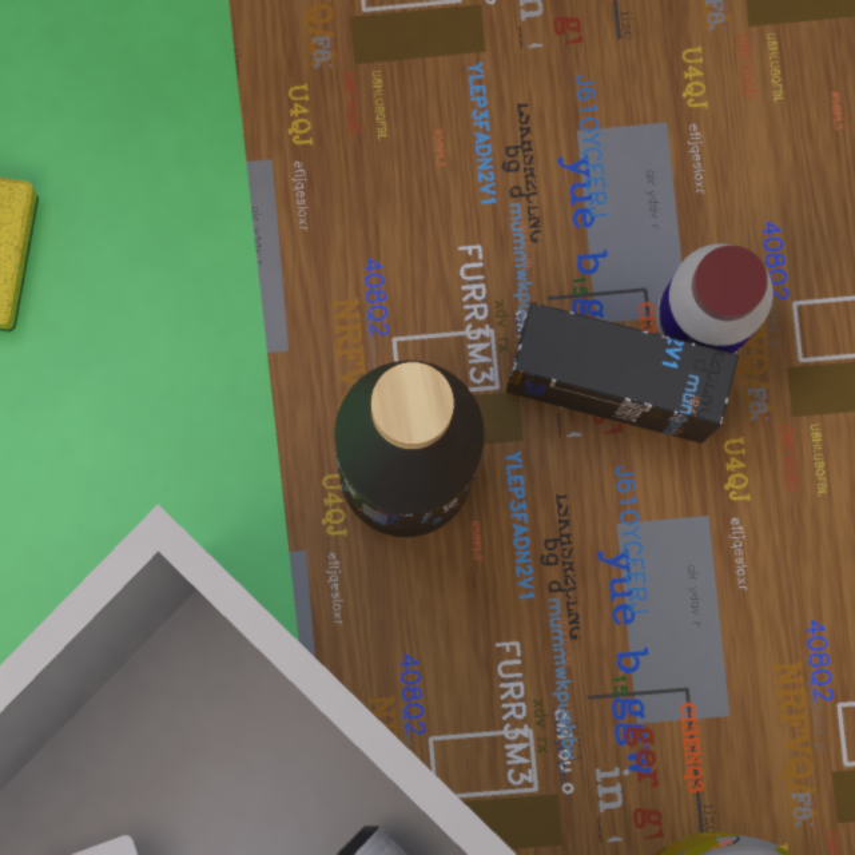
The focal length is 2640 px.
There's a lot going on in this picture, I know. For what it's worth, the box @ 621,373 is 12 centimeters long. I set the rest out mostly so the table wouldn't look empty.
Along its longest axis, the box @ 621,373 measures 12 centimeters.
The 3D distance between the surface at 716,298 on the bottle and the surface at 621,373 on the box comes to 7 centimeters.
